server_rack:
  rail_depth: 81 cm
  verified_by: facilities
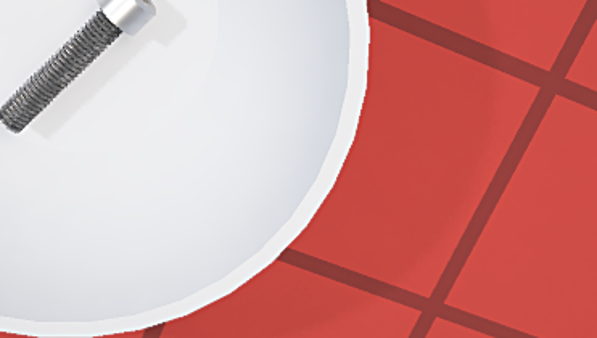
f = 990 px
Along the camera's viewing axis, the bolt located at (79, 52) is 18 cm out.
